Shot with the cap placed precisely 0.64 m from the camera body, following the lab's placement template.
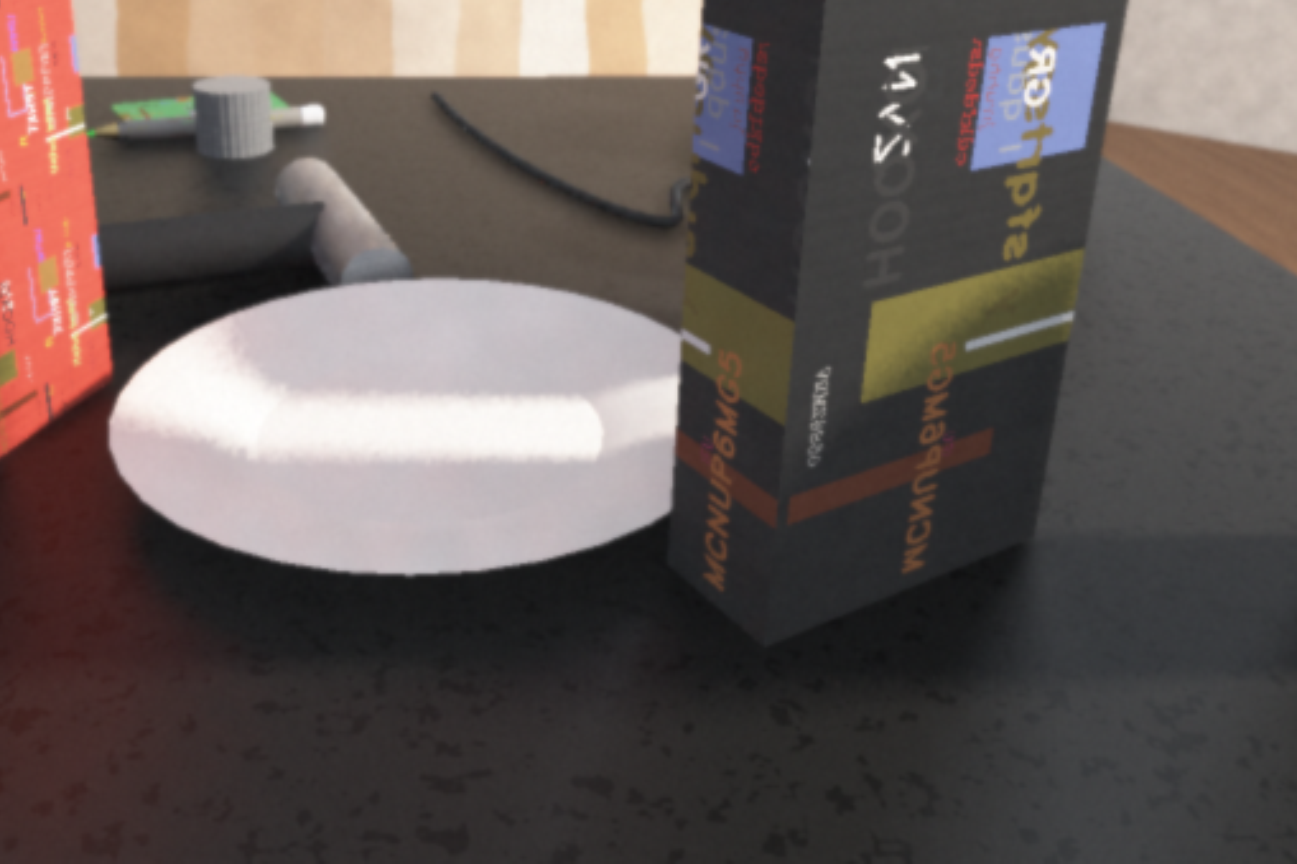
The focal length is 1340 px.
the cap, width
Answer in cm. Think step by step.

Depth = 64.0 cm (from the question)
Edges: (194, 117), (271, 117)
Span in the image = 271 - 194 = 77 px
Physical span = depth · span in the image / focal length = 64.0 · 77 / 1340 = 3.7 cm
